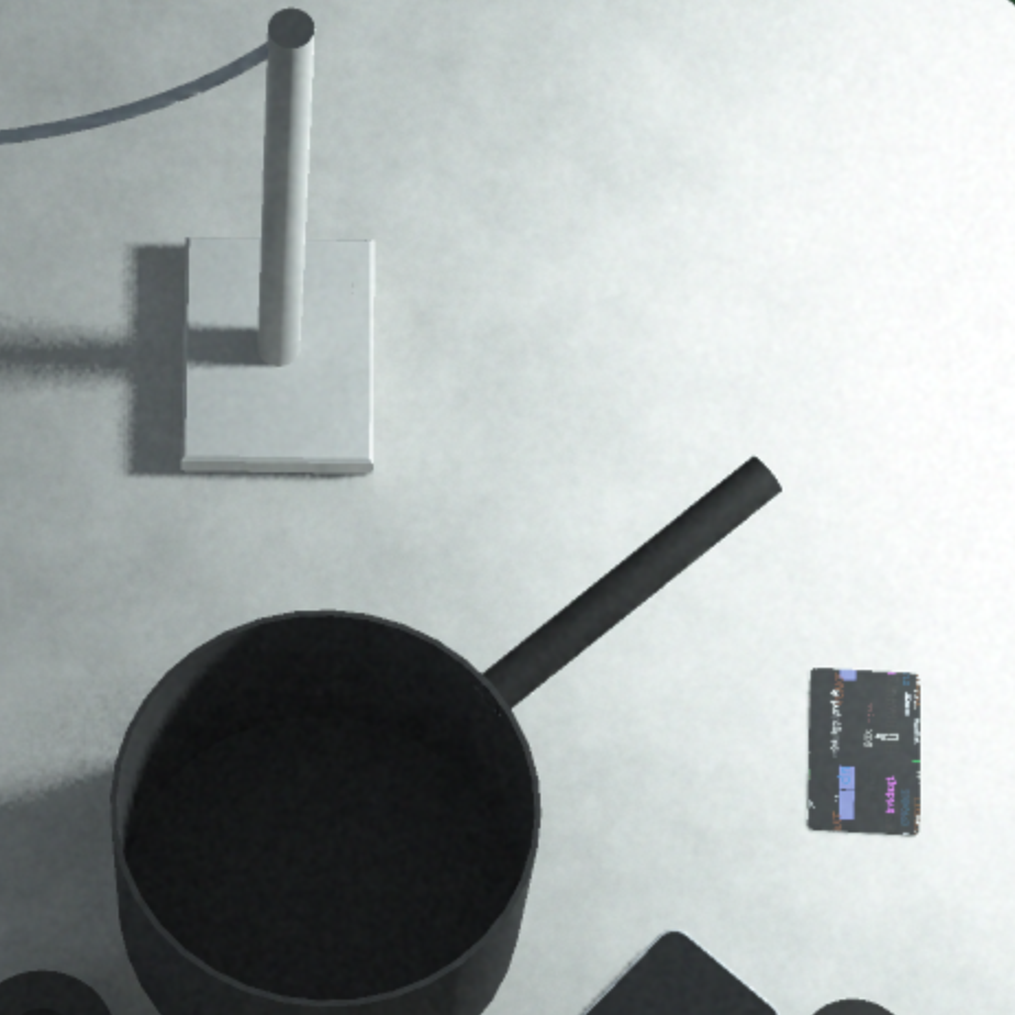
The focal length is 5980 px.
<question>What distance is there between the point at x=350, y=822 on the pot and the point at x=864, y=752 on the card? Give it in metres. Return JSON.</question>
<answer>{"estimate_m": 0.25}</answer>
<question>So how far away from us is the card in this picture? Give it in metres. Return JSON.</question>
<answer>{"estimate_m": 2.9}</answer>
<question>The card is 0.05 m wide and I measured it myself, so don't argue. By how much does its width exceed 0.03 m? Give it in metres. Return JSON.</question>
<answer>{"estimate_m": 0.02}</answer>
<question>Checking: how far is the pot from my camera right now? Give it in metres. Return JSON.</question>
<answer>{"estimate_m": 2.71}</answer>
